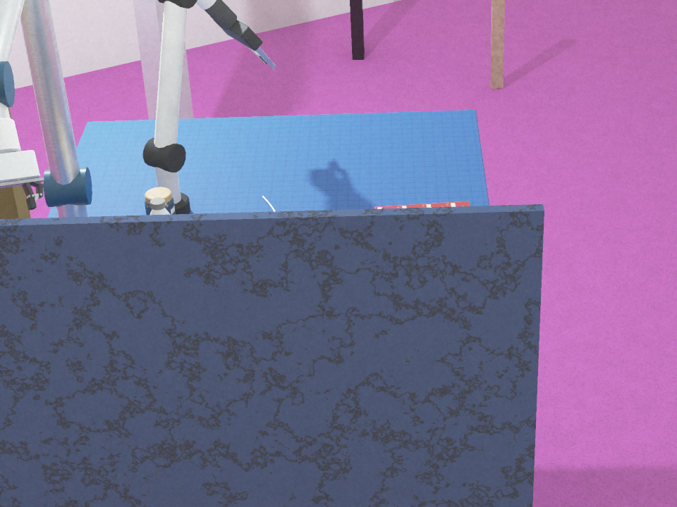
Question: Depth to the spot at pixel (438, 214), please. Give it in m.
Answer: approximately 1.96 m

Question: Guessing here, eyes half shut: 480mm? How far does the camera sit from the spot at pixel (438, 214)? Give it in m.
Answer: approximately 1.96 m

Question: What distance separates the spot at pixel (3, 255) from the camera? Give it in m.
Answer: approximately 2.02 m

